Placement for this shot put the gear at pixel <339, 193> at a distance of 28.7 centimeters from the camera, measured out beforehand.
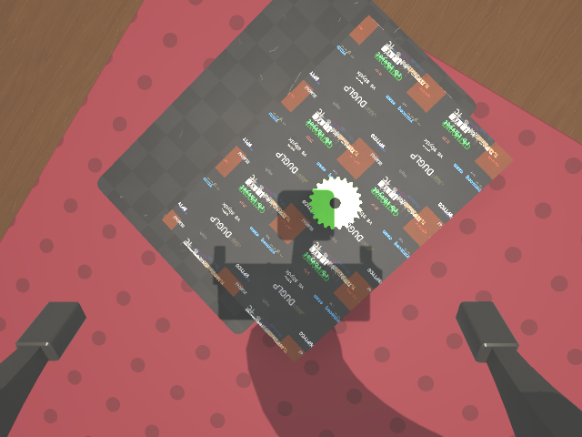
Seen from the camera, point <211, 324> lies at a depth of 34 centimeters.
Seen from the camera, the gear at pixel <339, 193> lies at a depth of 28.7 centimeters.
